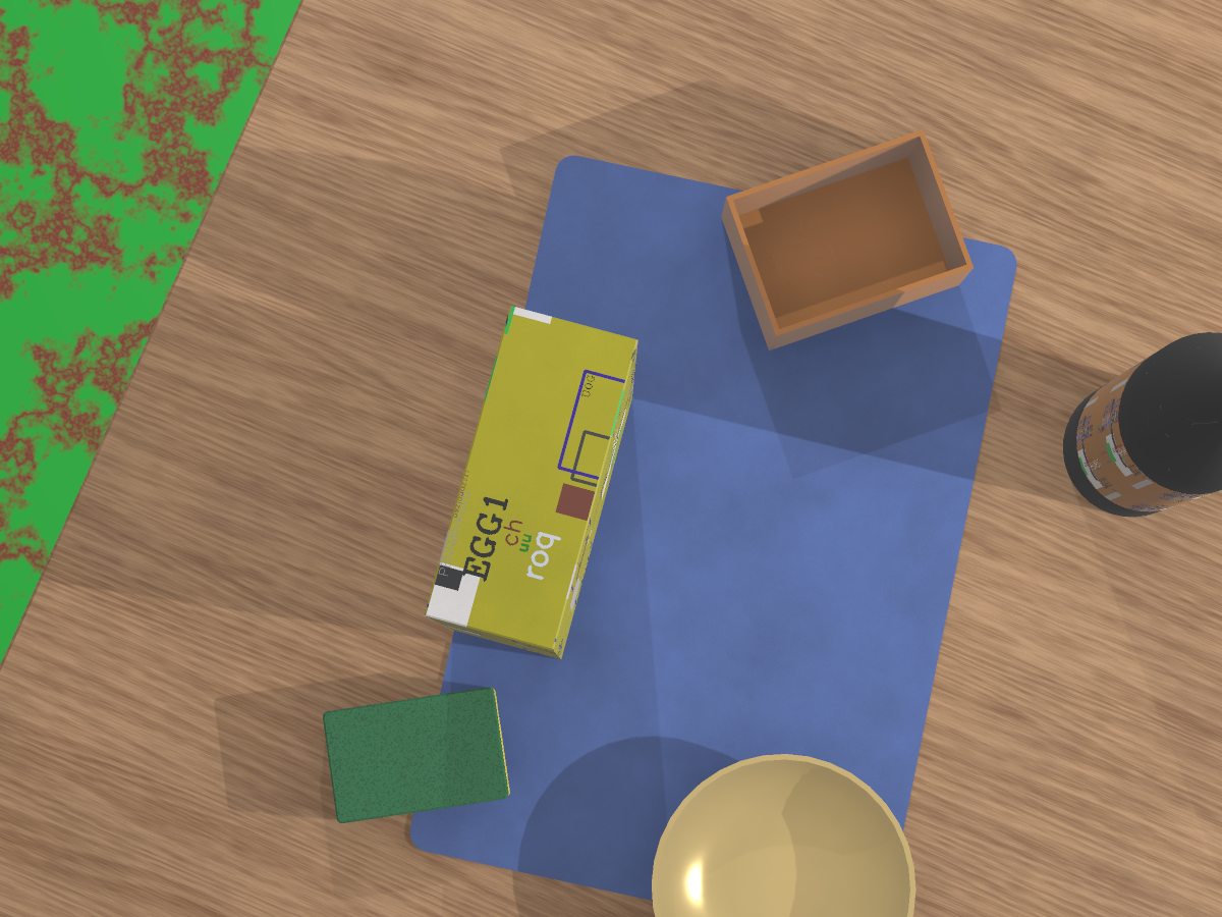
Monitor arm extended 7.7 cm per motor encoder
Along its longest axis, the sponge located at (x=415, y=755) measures 9 cm.
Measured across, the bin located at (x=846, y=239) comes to 12 cm.
